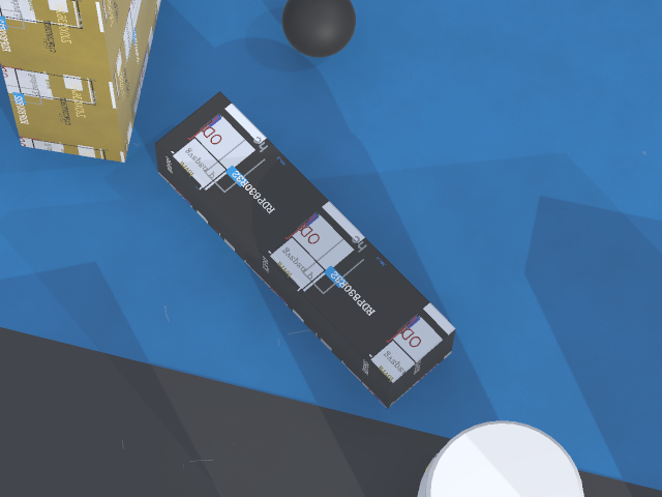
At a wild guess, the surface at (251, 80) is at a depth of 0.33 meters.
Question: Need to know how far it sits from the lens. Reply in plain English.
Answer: That's 1.21 meters.

